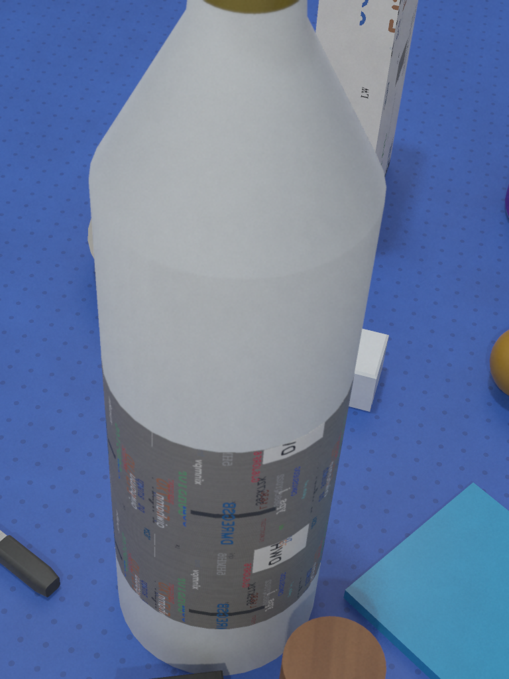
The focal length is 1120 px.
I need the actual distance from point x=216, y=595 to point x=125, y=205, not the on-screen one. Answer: 17.8 centimeters
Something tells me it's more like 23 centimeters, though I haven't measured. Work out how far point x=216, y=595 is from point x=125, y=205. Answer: 17.8 centimeters
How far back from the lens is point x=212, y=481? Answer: 37.2 centimeters
